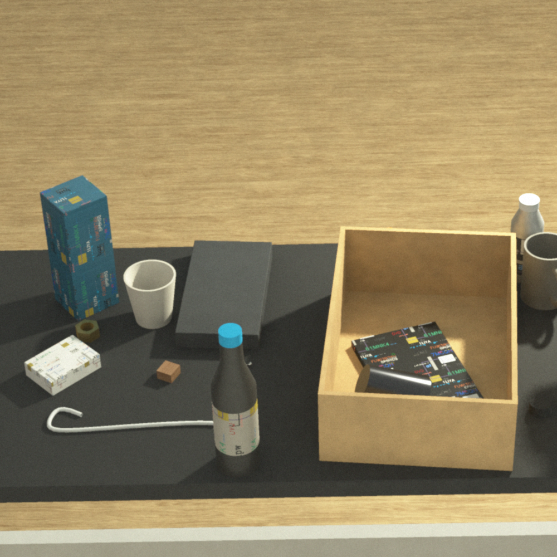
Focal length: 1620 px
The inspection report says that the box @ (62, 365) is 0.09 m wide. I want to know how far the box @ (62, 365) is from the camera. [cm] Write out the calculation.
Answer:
Real size ~ 9.0 cm (given)
Endpoints: (34, 381), (90, 348)
Apparent size = sqrt((90 - 34)**2 + (381 - 348)**2) = 65 px
Distance = focal length * real size / apparent size = 1620 * 9.0 / 65 = 224.3 cm
